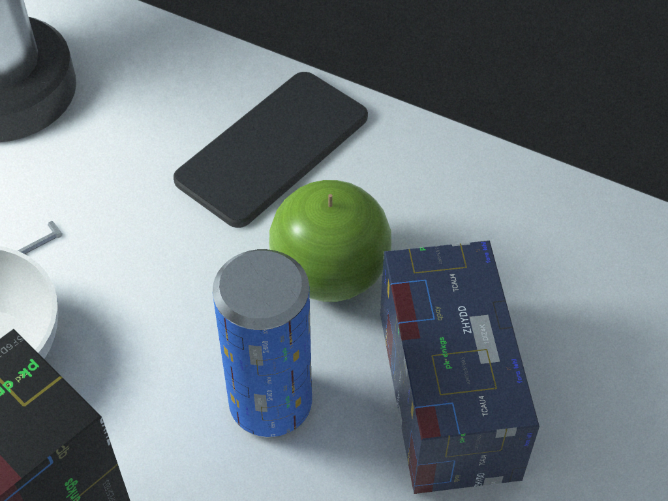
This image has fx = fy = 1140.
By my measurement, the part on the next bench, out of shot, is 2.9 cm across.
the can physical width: 5.1 cm
